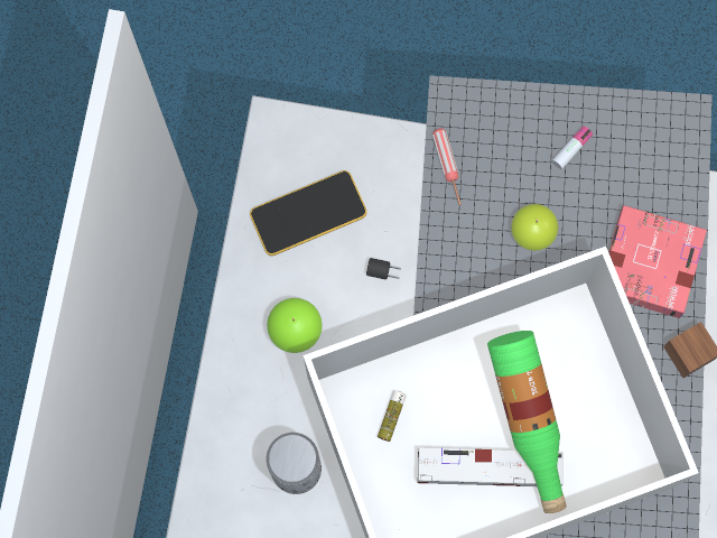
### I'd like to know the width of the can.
0.07 m

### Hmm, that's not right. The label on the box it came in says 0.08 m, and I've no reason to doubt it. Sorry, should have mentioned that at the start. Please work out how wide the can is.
0.08 m

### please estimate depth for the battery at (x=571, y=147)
2.91 m

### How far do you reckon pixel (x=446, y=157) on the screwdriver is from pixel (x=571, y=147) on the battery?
0.21 m

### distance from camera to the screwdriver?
2.9 m

